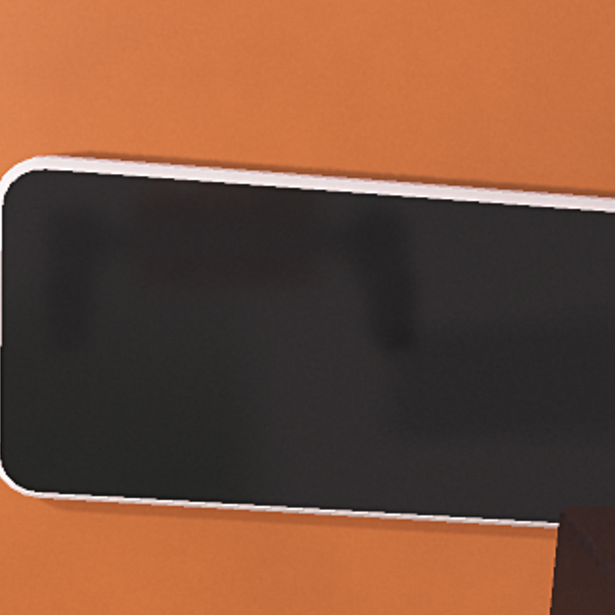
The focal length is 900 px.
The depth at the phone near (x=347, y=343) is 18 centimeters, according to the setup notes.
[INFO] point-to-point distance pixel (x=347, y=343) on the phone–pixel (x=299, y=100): 4.9 centimeters
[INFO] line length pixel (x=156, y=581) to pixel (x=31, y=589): 2.8 centimeters
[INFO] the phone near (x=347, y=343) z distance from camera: 18 centimeters
